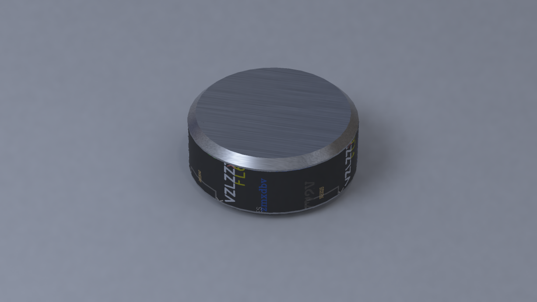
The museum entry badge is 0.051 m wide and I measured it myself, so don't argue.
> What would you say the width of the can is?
0.083 m.
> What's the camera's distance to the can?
0.799 m.
